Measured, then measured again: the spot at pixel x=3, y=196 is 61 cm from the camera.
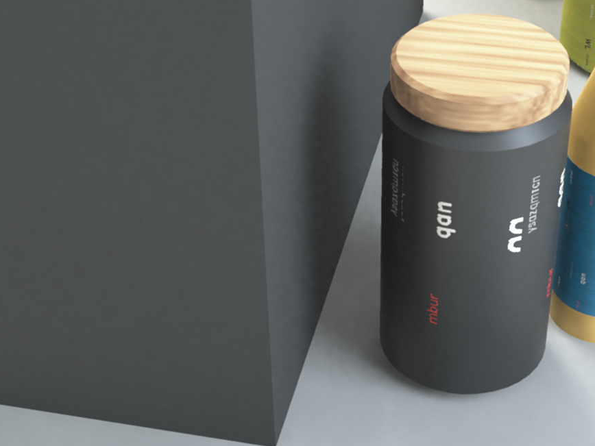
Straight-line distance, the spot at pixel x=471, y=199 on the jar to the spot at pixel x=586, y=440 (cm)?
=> approximately 15 cm
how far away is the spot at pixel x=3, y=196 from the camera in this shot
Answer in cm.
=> 61 cm
